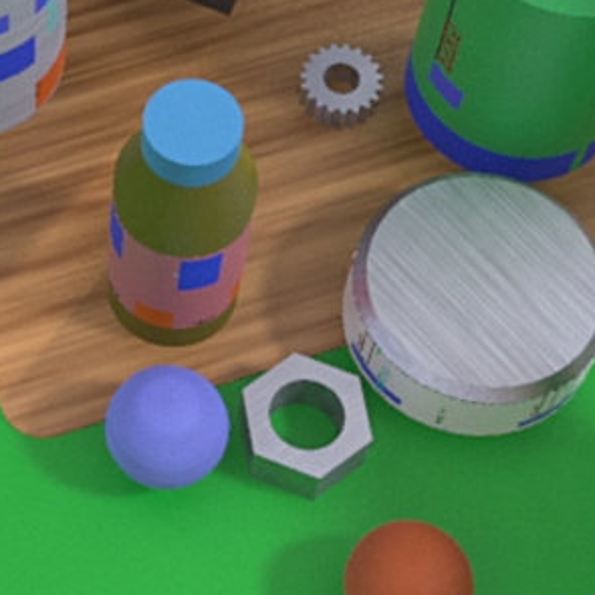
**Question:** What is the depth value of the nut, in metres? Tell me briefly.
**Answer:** Roughly 0.69 metres from the viewpoint.

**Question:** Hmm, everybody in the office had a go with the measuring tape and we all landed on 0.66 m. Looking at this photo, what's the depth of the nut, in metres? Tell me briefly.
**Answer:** Depth: 0.66 metres.

